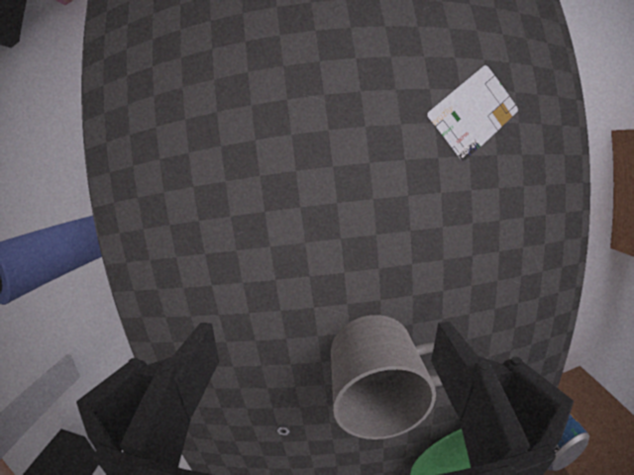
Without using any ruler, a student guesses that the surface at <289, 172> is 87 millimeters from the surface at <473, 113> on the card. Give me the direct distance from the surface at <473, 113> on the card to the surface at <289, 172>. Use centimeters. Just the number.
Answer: 17.4
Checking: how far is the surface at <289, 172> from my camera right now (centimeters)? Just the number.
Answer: 25.4
